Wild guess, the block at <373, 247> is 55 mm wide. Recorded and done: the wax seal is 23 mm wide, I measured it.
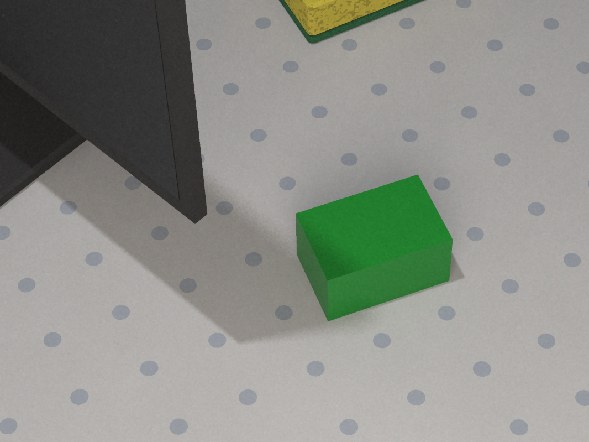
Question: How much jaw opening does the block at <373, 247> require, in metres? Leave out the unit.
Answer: 0.078

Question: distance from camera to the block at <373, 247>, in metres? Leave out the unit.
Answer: 0.904

